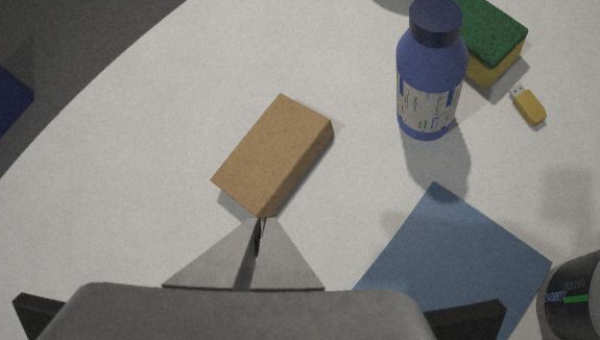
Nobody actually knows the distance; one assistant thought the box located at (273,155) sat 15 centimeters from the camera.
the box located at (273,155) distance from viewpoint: 26.5 centimeters
